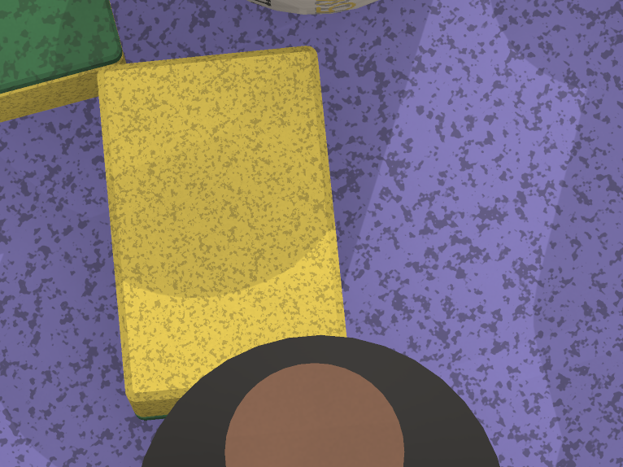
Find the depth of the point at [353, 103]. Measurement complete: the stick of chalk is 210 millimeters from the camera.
869 millimeters

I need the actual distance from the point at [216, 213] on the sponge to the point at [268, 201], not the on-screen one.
13 millimeters

